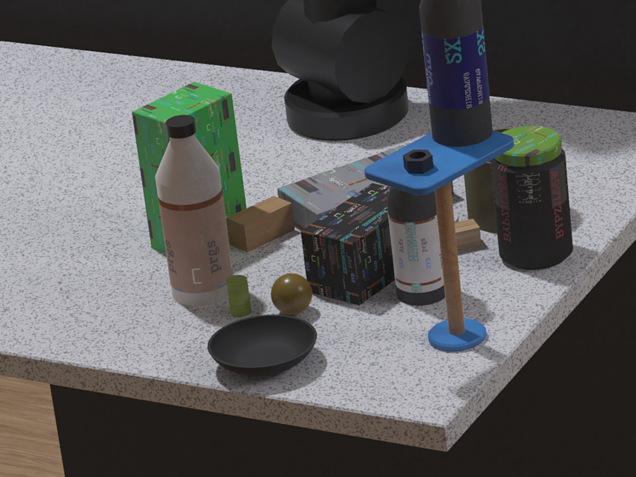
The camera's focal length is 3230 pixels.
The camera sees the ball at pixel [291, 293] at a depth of 3.29 m.
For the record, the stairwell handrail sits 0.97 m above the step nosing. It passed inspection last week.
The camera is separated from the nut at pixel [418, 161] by 3.1 m.
